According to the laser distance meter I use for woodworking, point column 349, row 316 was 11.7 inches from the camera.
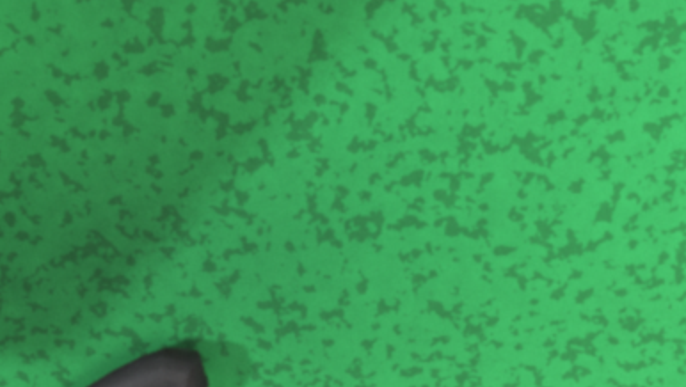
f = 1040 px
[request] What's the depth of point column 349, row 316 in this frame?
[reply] 11.7 inches.
